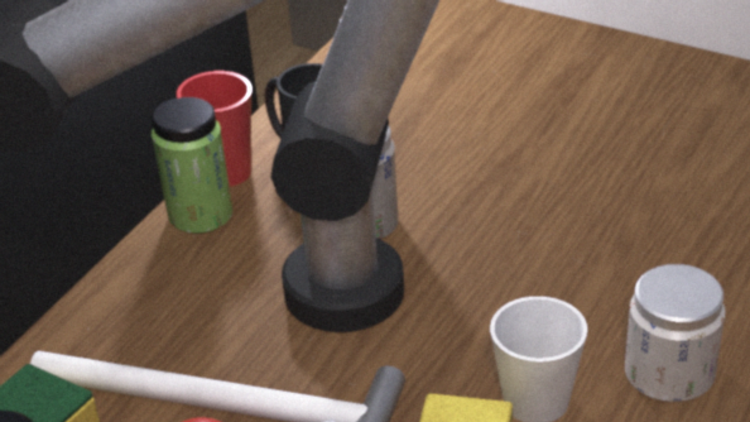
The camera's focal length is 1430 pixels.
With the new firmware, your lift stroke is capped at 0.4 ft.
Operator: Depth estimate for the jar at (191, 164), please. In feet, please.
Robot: about 4 ft
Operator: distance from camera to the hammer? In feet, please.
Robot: about 4 ft
